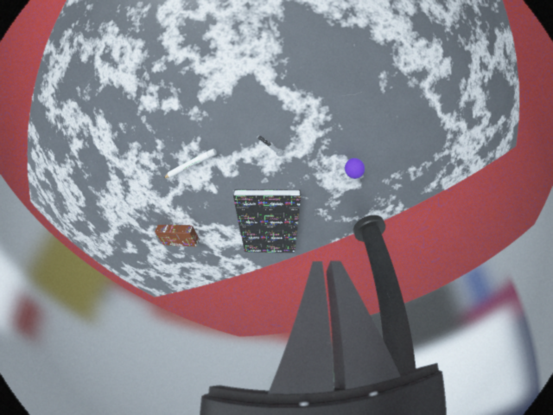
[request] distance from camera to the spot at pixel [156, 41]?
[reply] Somewhere near 20.7 centimetres.
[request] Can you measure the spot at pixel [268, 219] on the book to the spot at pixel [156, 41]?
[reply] Looks like 42.7 centimetres.
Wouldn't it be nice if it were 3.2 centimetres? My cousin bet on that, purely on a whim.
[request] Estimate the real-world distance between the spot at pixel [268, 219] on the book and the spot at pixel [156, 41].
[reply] About 42.7 centimetres apart.
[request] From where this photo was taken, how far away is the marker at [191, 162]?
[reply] It's about 36.1 centimetres away.
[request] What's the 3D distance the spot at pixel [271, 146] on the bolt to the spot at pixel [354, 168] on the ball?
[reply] My estimate is 15.4 centimetres.
